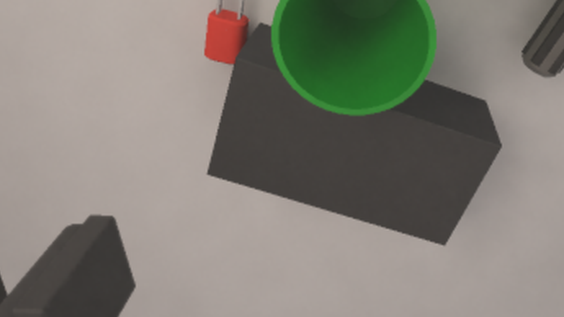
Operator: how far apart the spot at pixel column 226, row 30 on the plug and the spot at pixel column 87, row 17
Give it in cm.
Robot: Around 9.4 centimetres
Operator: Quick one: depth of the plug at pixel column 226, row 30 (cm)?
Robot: Around 30.5 centimetres
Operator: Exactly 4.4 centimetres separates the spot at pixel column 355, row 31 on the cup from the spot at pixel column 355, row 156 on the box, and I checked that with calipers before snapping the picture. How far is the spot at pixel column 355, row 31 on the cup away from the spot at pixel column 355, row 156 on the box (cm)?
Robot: 4.4 centimetres
